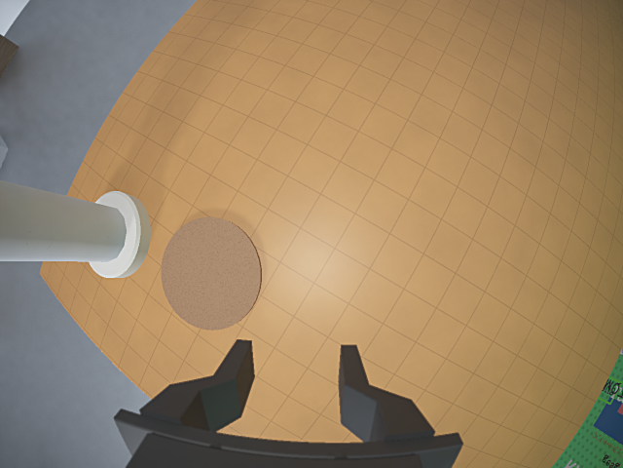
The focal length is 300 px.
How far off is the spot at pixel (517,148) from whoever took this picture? about 233 mm
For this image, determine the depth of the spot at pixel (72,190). about 292 mm
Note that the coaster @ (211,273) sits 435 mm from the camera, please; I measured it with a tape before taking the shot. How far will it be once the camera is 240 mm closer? 195 mm
